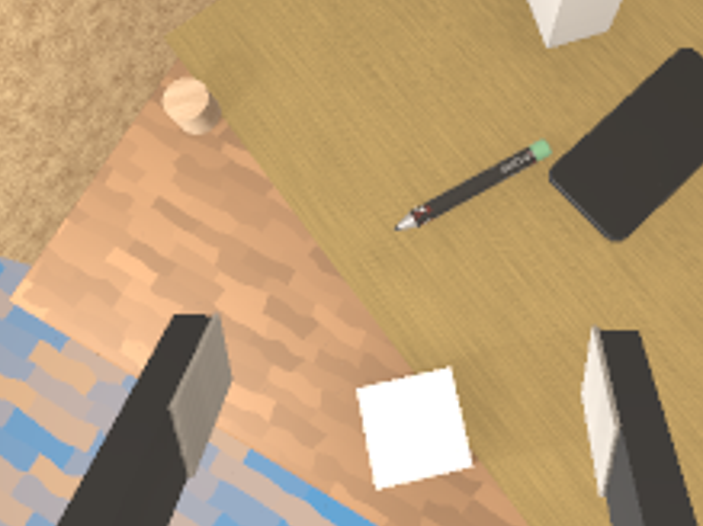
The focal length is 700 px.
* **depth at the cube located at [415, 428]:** 423 mm
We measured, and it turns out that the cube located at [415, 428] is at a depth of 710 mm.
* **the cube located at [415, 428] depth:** 710 mm
